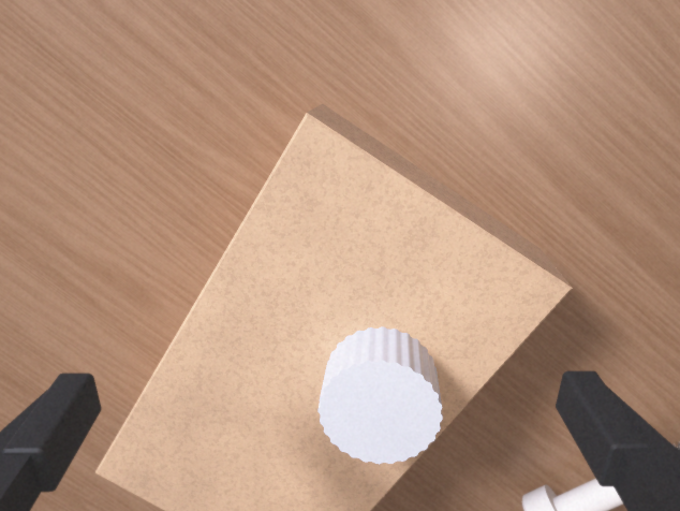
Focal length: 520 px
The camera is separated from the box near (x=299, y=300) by 16.1 centimeters.
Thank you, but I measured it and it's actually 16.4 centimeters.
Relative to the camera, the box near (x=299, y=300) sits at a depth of 16.4 centimeters.
